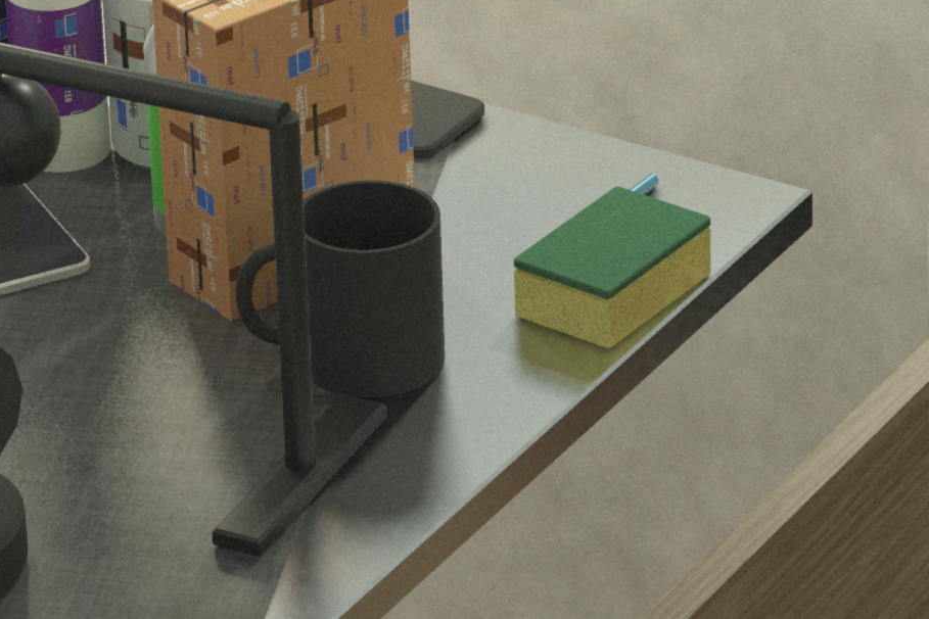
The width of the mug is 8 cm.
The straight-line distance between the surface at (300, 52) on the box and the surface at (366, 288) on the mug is 16 cm.
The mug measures 8 cm across.
